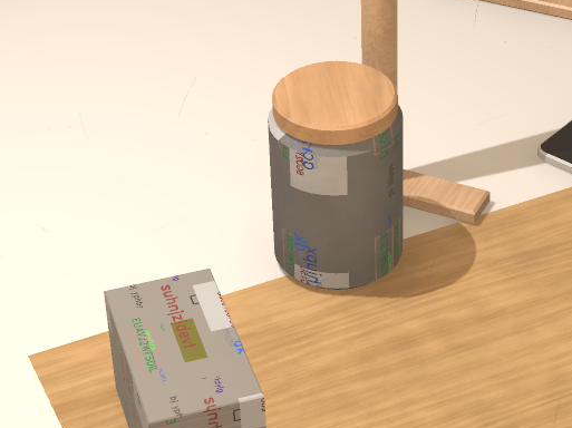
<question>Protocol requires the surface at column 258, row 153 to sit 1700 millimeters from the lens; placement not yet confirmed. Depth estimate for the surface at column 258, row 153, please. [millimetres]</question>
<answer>1276 millimeters</answer>
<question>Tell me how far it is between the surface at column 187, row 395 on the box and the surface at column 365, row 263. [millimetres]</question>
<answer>219 millimeters</answer>
